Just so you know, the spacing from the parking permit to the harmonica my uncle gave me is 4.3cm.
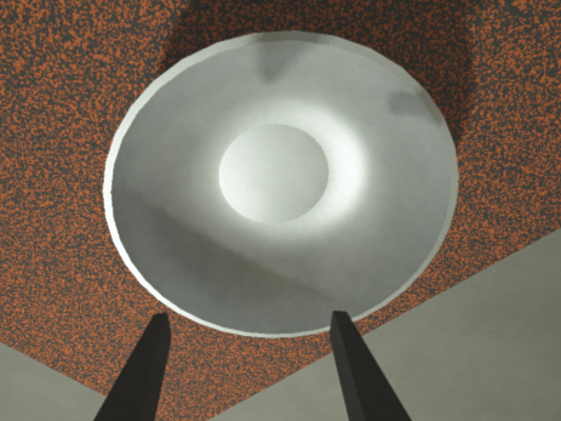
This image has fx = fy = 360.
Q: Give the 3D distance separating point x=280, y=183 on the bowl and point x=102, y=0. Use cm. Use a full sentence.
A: The distance from point x=280, y=183 on the bowl to point x=102, y=0 is 12.1 cm.
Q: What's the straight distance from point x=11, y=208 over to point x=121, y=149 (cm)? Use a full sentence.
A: Taking depth into account, point x=11, y=208 and point x=121, y=149 are 11.6 cm apart.
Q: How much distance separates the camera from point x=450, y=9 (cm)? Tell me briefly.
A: The camera sees point x=450, y=9 at a depth of 16.6 cm.
